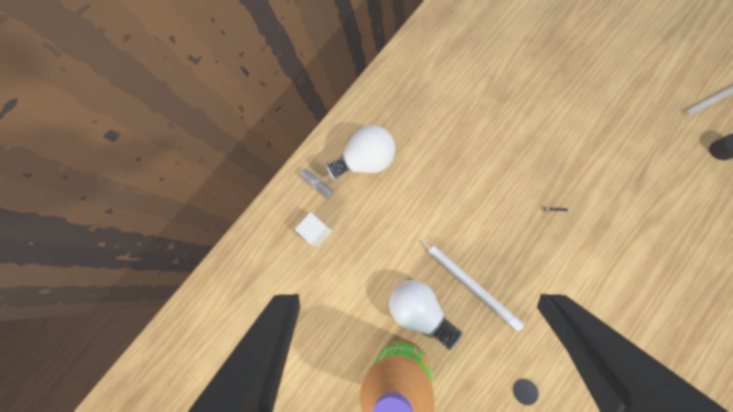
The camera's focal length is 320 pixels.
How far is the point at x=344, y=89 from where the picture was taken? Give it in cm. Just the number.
90.4
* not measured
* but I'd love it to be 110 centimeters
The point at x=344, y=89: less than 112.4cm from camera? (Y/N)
Y
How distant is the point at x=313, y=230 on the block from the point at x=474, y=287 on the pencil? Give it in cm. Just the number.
19.9
